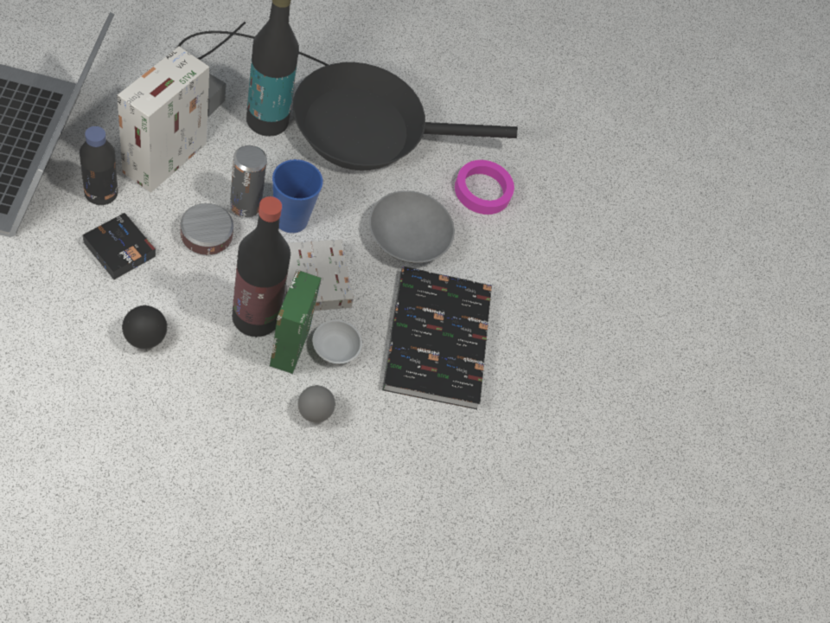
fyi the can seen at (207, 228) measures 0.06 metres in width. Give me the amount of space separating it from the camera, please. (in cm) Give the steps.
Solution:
True span ≈ 6.0 cm (given)
Edges: (181, 229), (233, 229)
Apparent span = 233 − 181 = 52 px
Focal length ≈ 1040 px
Distance = focal length × true span / apparent span = 1040 × 6.0 / 52 = 120.0 cm
